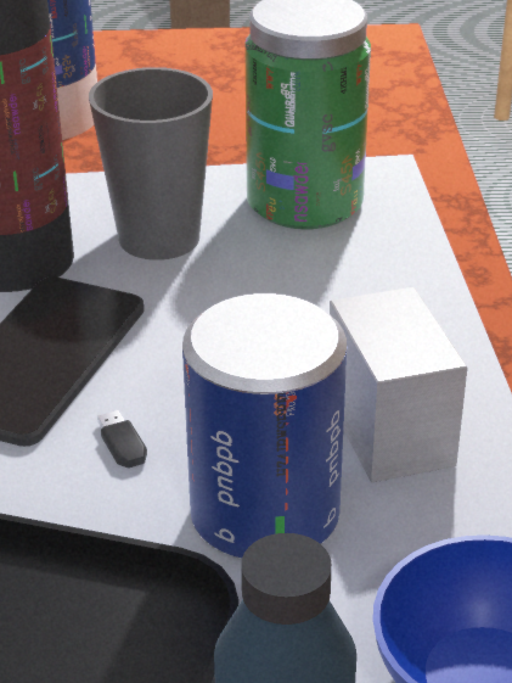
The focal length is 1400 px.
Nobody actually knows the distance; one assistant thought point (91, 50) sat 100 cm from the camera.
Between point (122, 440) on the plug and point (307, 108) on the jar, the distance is 25.3 cm.
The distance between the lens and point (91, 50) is 101.3 cm.
